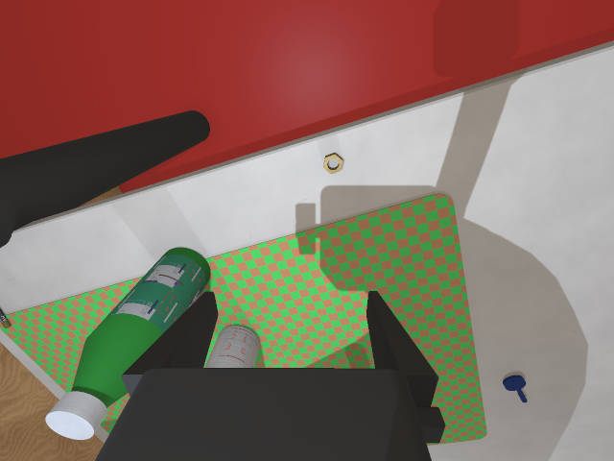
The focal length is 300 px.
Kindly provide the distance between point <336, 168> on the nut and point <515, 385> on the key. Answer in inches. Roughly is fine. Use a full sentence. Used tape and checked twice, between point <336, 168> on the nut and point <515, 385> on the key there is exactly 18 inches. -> The vector from point <336, 168> on the nut to point <515, 385> on the key has a length of 18 inches.
